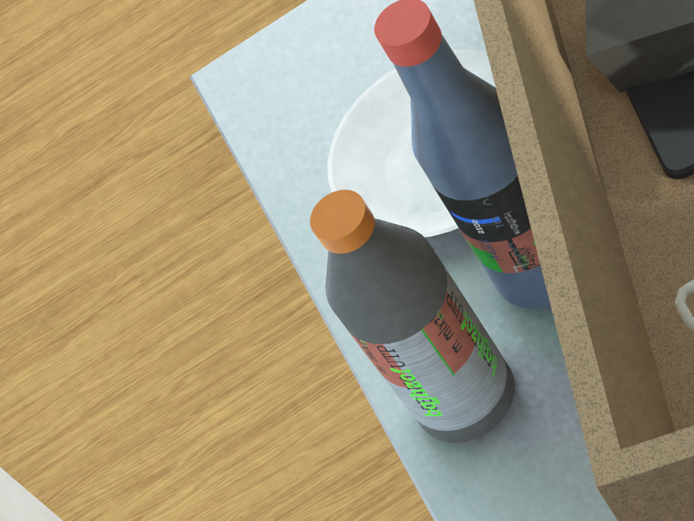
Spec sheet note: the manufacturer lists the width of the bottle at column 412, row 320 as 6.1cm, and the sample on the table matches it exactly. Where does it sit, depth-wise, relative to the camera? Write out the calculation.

Actual size = 6.1 cm, as given
Edge pixels: (359, 345), (454, 282)
Apparent size = sqrt((454 - 359)^2 + (345 - 282)^2) = 114 px
Focal length ≈ 1890 px
Depth = focal length * actual size / apparent size = 1890 * 6.1 / 114 = 101.1 cm
